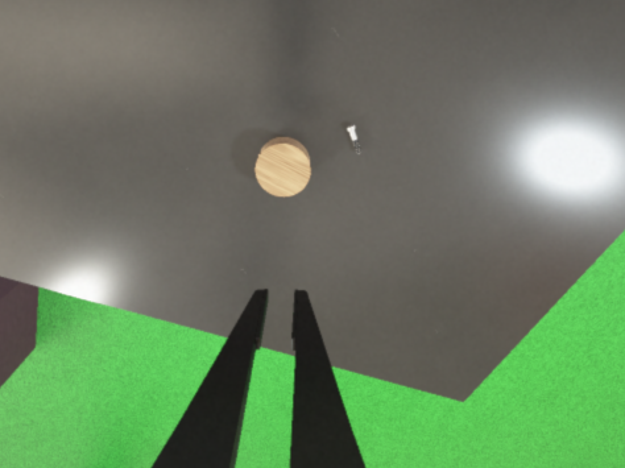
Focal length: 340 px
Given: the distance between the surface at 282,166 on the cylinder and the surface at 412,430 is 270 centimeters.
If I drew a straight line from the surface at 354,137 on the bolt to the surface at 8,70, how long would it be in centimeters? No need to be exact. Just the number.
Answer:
38
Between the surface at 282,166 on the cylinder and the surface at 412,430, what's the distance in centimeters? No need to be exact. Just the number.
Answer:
270
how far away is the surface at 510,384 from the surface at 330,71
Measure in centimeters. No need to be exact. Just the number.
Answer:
259
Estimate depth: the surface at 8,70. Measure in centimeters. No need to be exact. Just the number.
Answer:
36
